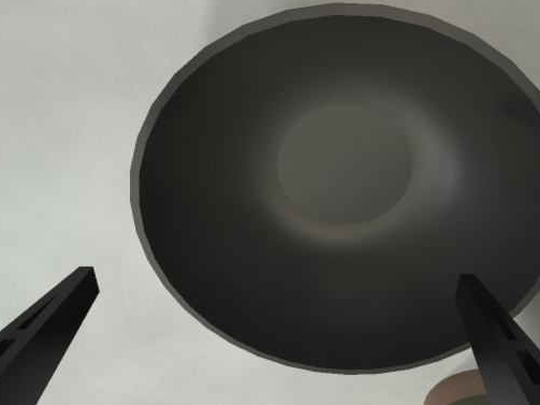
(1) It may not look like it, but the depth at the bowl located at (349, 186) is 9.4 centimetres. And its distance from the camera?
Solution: 9.4 centimetres
